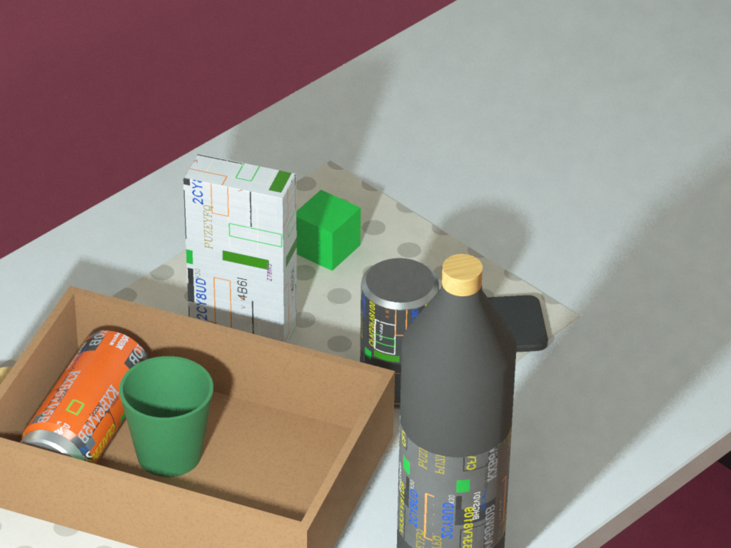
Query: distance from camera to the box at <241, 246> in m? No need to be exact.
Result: 2.5m
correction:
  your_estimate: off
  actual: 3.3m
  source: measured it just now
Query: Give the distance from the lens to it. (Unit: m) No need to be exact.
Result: 3.3m
